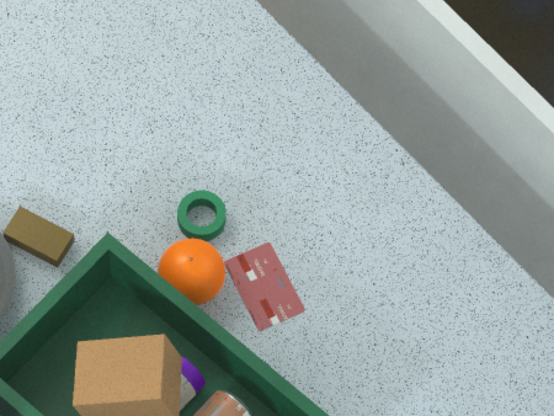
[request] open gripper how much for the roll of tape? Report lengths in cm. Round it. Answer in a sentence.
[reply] It's about 5 centimeters across.
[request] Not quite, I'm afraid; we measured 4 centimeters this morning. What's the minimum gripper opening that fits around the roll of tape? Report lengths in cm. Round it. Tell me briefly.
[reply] From what you told me, 4 centimeters.
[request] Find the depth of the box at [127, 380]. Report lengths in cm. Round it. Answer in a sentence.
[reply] It's 190 centimeters away.
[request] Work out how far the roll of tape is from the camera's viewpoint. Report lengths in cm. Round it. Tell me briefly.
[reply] 204 centimeters.
